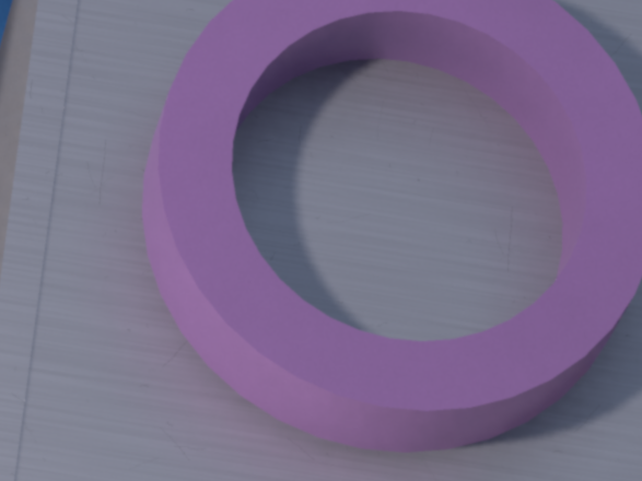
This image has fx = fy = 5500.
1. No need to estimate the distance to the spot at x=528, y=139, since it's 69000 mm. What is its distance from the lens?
That 69000 mm doesn't fit this picture. I'd estimate 1192 mm.
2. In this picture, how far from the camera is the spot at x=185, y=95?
1155 mm
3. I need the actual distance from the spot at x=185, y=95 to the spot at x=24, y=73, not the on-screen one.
50 mm
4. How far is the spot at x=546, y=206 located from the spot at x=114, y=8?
102 mm
